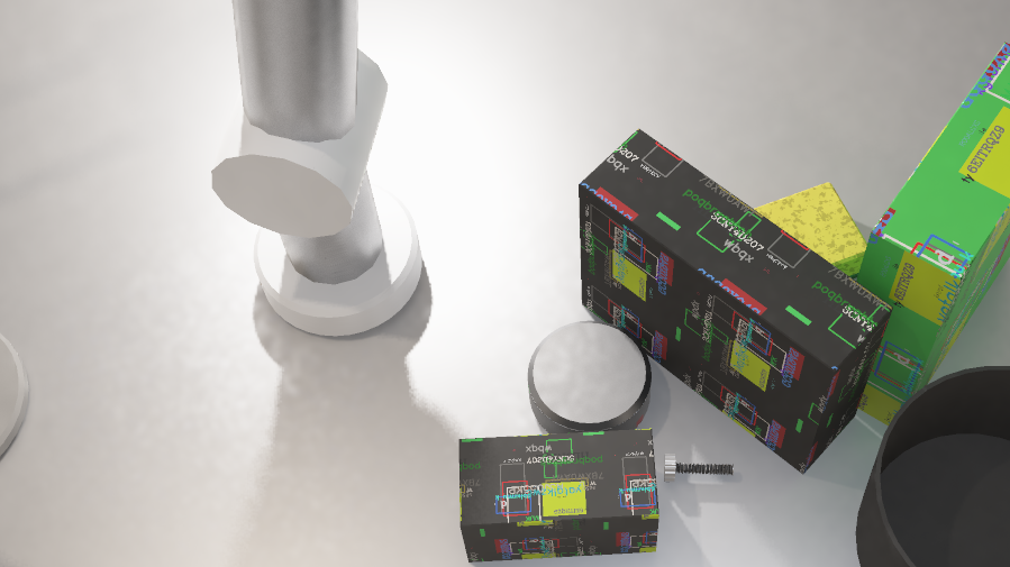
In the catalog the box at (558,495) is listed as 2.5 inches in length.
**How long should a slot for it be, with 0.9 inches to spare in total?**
3.4 inches

